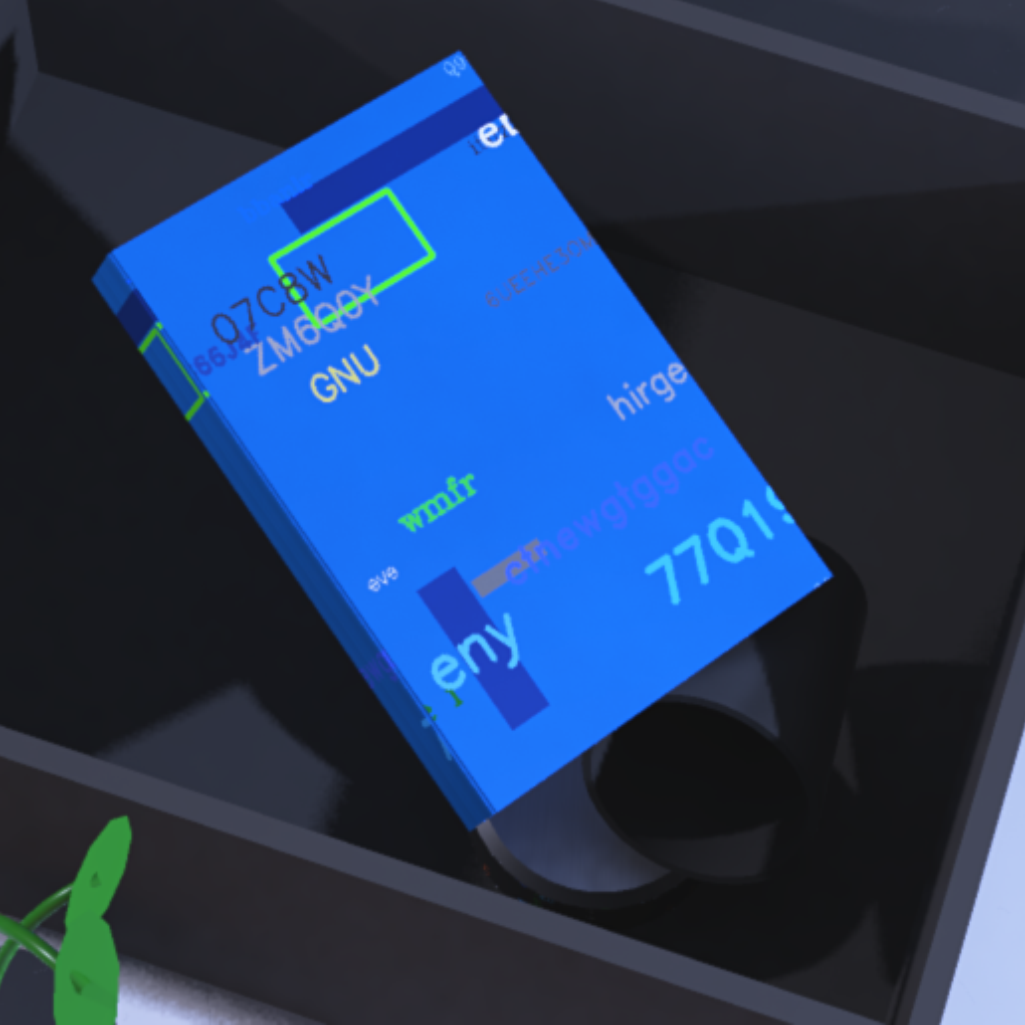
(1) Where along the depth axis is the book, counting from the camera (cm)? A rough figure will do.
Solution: 112 cm
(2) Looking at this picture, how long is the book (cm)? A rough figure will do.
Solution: 20 cm
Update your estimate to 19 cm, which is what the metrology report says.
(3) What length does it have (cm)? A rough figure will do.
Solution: 19 cm
